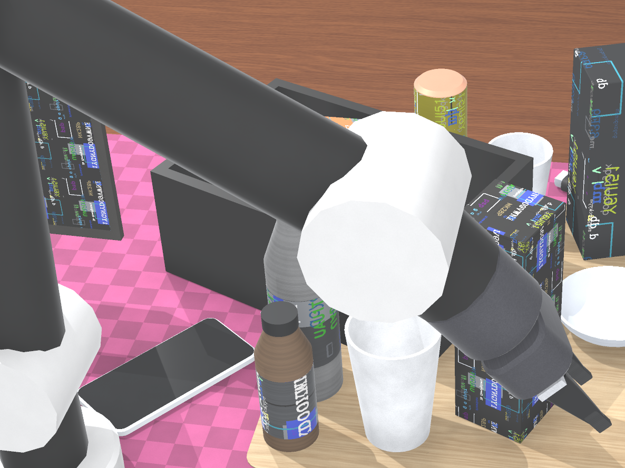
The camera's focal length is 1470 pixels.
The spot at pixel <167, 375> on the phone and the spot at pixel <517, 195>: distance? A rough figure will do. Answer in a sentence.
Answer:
My estimate is 15 inches.
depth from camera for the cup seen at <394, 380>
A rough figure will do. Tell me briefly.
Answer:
Roughly 46 inches from the viewpoint.
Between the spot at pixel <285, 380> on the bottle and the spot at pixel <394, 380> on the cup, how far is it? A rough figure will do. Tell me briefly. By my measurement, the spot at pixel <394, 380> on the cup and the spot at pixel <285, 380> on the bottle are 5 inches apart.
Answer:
Based on your figure, 5 inches.
